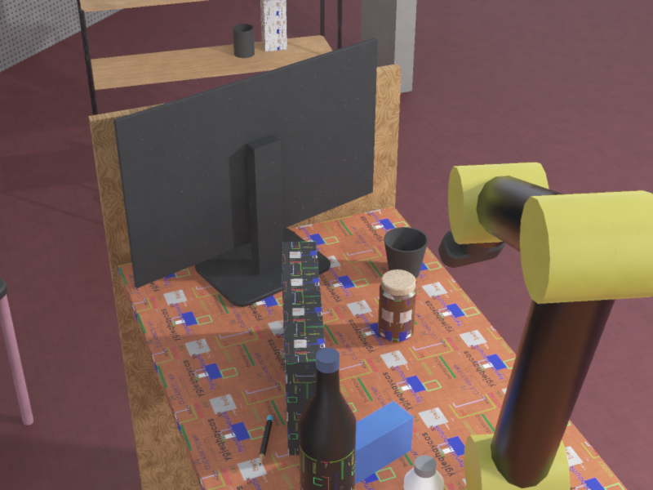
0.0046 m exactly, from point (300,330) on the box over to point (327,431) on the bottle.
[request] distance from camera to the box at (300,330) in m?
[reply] approx. 1.55 m
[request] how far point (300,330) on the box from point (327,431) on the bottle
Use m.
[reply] It looks closer to 0.225 m, so I'd double-check that 0.0046 m.
